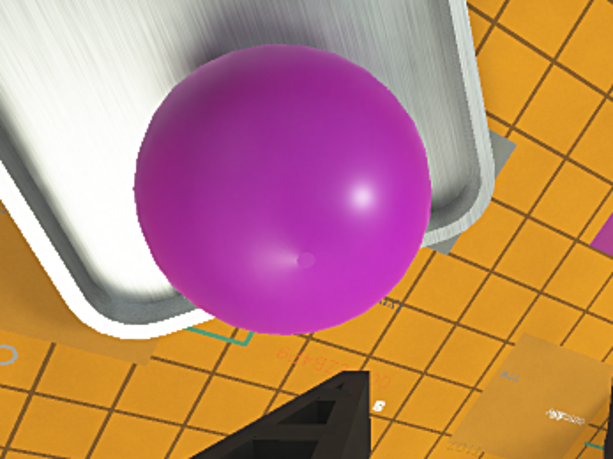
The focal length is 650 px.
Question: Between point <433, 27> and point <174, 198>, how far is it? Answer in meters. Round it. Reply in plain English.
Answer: Measured point to point, point <174, 198> and point <433, 27> are 0.09 metres apart.

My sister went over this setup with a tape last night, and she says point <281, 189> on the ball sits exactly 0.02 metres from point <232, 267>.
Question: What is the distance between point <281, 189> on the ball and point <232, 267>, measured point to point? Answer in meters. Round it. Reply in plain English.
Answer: The straight-line distance between point <281, 189> on the ball and point <232, 267> is 0.02 metres.

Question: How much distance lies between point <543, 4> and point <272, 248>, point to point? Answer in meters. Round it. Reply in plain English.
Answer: Measured point to point, point <543, 4> and point <272, 248> are 0.12 metres apart.

